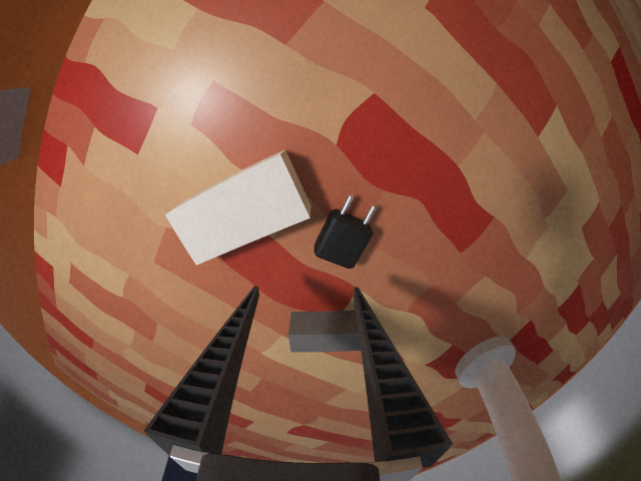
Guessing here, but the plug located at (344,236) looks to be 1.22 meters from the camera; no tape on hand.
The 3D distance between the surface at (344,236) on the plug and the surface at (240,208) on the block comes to 0.08 meters.
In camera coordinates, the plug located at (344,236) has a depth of 0.19 meters.
